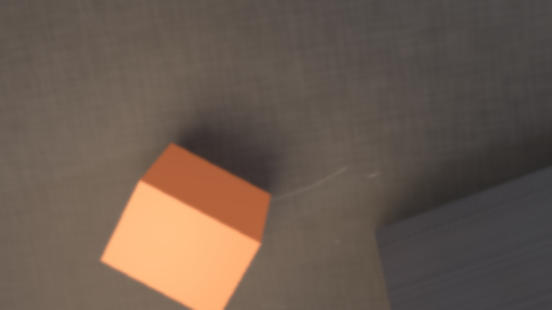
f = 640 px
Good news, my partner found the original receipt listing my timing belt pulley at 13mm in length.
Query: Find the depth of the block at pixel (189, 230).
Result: 175mm
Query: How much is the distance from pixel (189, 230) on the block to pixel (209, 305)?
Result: 23mm
